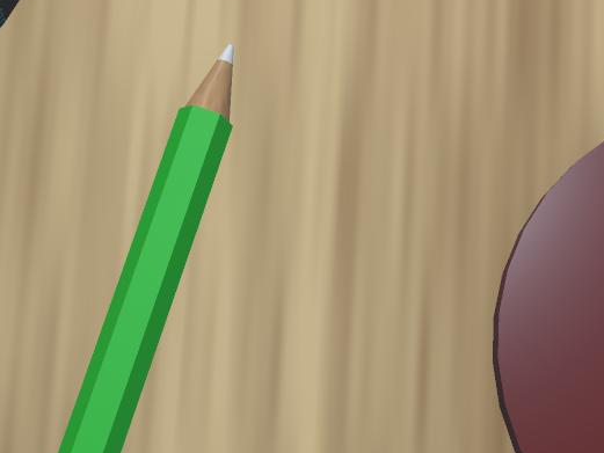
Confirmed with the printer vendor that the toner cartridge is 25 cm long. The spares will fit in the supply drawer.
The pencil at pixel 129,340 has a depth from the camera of 22 cm.
